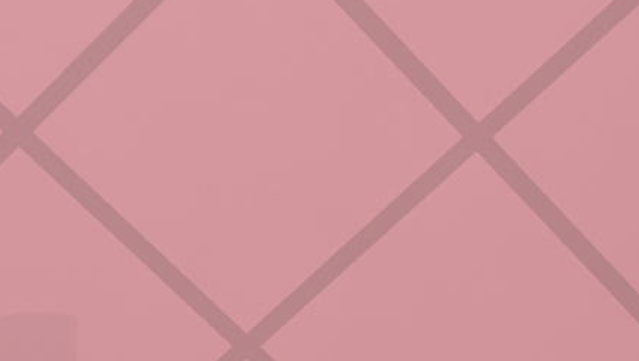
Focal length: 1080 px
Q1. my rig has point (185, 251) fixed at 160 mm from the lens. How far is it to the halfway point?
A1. 80 mm.

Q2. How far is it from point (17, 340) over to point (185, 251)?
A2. Approximately 30 mm.

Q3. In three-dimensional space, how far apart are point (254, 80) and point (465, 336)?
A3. Approximately 51 mm.

